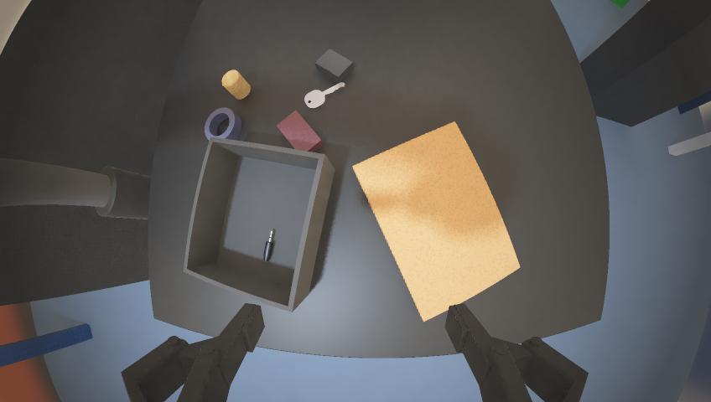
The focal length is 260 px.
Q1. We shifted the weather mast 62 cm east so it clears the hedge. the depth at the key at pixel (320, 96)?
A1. 29.8 cm

